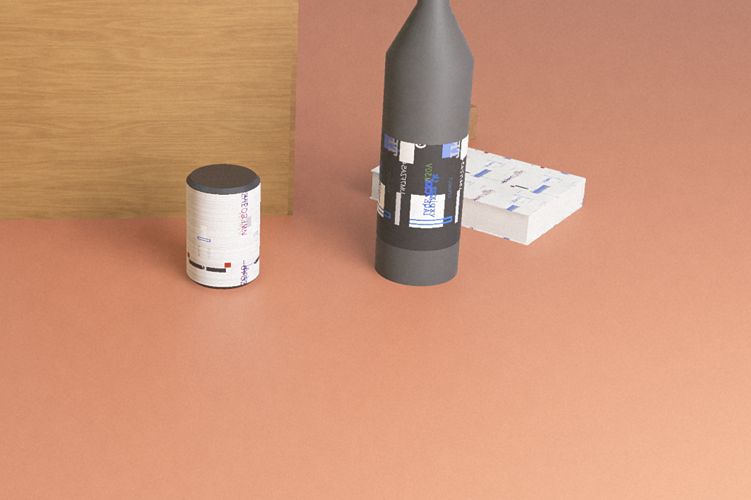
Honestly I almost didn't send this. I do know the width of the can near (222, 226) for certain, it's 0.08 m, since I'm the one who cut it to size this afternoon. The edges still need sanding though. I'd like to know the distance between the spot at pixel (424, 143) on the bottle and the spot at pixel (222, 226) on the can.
0.24 m.
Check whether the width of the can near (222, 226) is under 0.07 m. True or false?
False.
